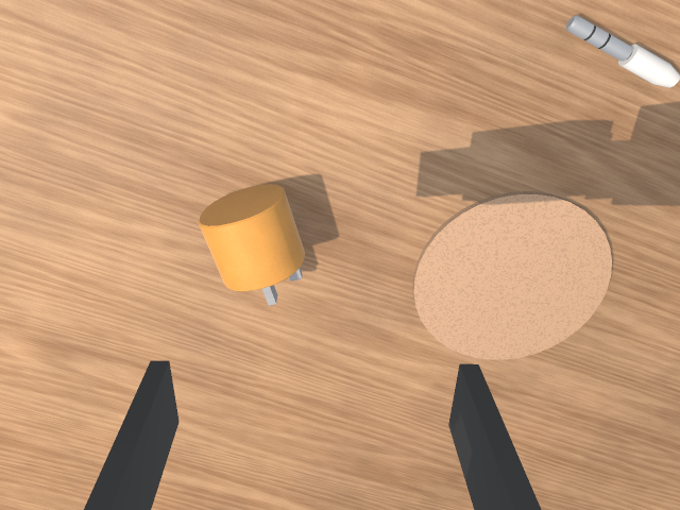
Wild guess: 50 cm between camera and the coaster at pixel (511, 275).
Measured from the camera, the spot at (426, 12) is 21.6 cm away.
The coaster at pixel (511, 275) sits 27.3 cm from the camera.
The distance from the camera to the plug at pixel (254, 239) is 21.6 cm.
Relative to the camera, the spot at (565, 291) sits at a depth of 27.8 cm.
